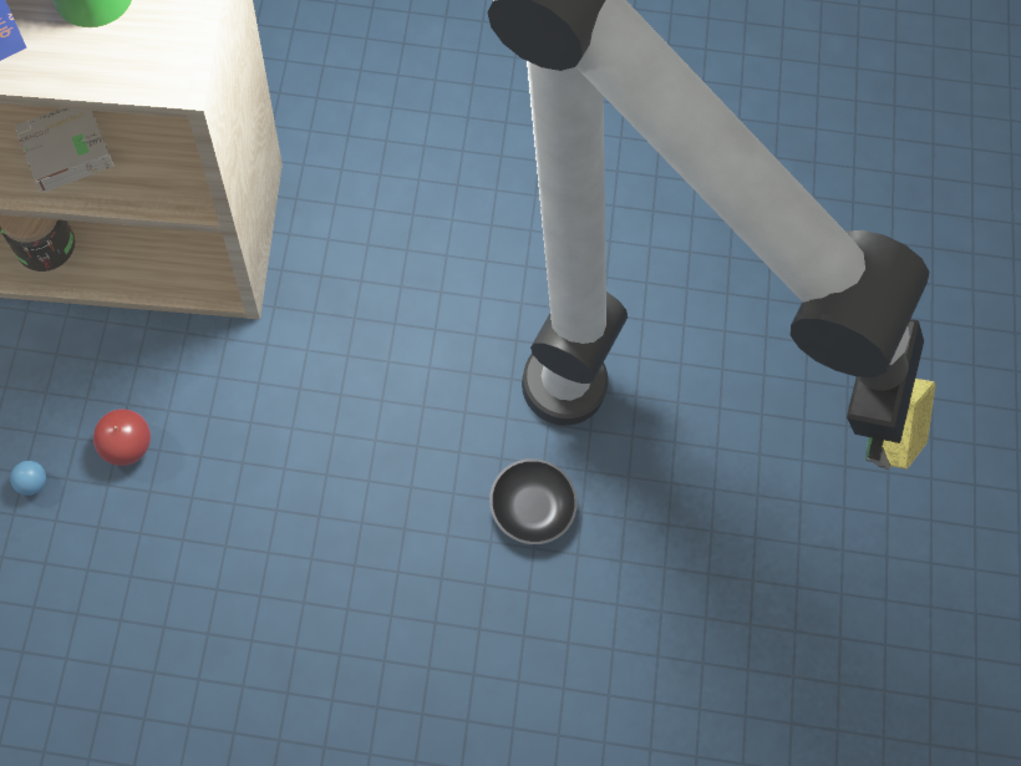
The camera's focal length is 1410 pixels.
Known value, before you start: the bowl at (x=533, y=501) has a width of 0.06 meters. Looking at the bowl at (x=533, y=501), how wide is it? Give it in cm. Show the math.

True span = 6.0 cm (from the question)
Answer: 6.0 cm
